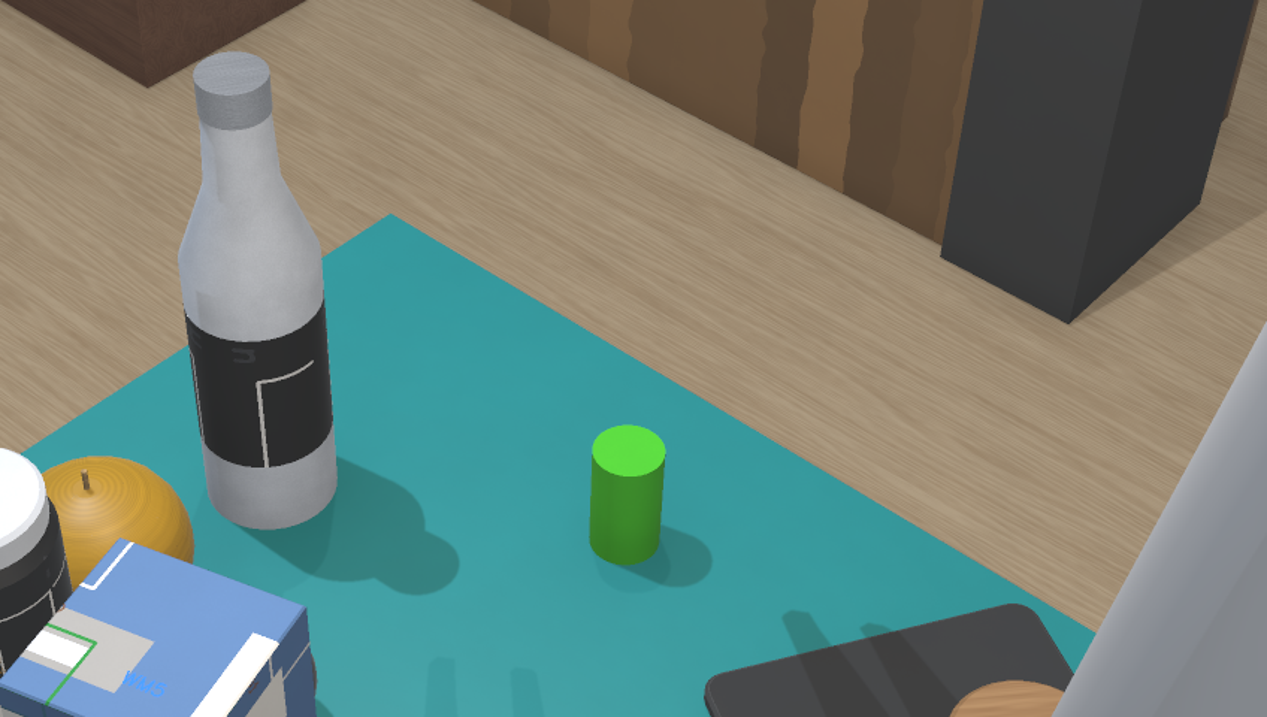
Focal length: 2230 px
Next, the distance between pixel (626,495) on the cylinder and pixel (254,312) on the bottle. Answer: 7.1 in
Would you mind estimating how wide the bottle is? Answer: 2.3 in
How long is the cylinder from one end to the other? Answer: 2.5 in
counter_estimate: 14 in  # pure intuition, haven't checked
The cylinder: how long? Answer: 2.5 in
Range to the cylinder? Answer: 38.5 in
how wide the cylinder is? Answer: 1.2 in
